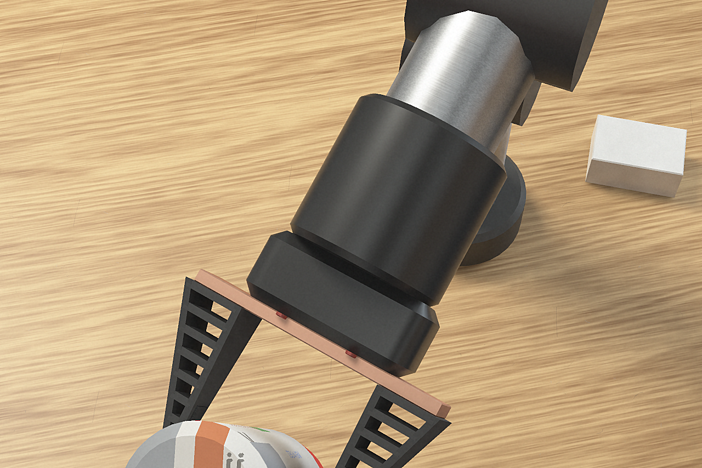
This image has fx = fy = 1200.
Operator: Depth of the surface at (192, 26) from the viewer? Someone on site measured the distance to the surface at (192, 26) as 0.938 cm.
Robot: It looks closer to 0.938 m, so I'd double-check that 0.938 cm.
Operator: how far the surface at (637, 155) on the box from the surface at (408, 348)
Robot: 0.408 m
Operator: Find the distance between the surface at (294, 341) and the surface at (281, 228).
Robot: 0.09 m
